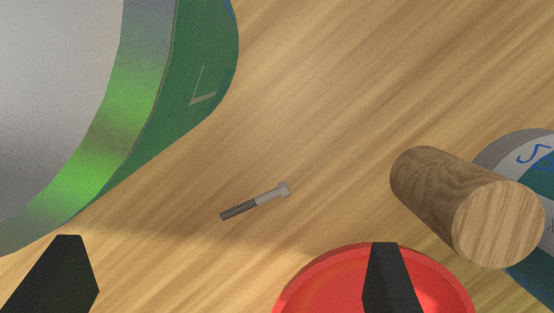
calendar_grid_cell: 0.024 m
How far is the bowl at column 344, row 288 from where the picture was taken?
0.163 m

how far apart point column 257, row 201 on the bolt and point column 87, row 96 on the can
0.116 m

